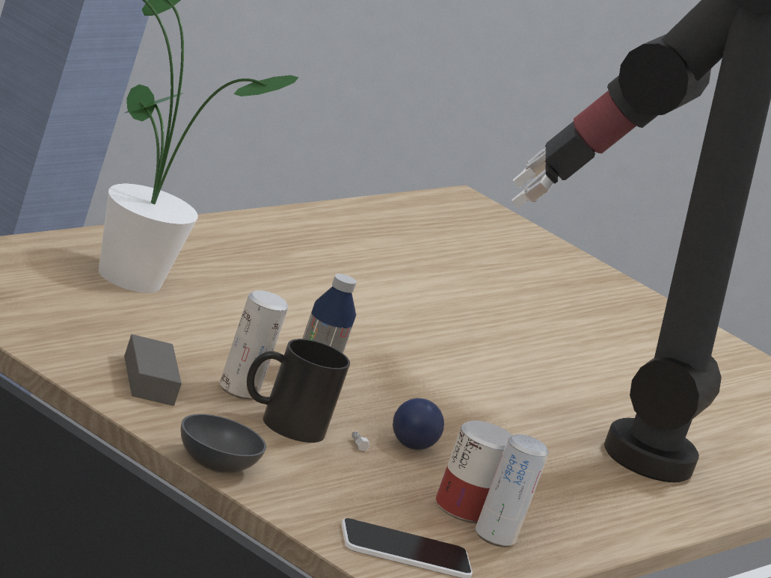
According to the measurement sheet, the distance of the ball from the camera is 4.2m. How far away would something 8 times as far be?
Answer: 33.6m
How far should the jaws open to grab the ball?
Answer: 0.06m
